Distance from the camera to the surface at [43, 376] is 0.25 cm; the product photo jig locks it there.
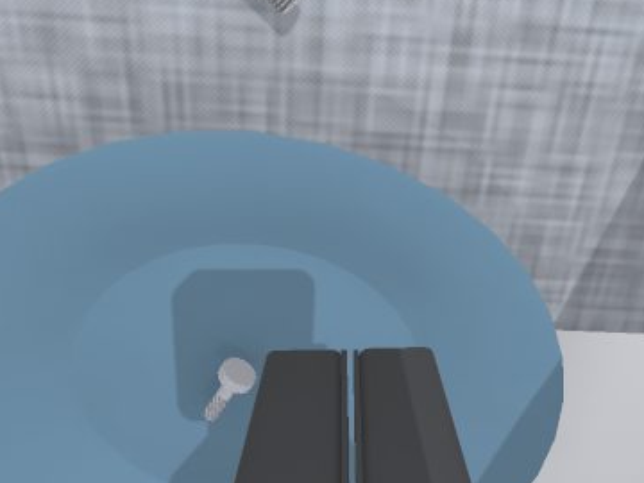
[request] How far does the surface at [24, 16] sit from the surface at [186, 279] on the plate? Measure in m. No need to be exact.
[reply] approximately 0.09 m
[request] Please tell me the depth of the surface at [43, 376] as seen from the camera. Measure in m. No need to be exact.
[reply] About 0.25 m, going by the photo. Is 0.25 cm a typo?
